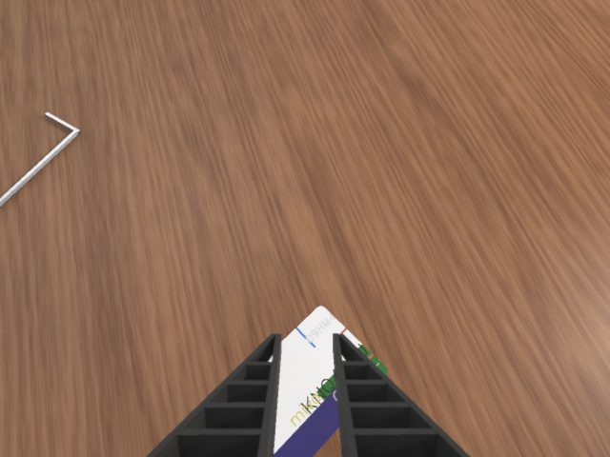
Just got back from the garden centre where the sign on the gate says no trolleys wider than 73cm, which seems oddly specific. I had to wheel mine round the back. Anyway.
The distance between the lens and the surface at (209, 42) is 37.2cm.
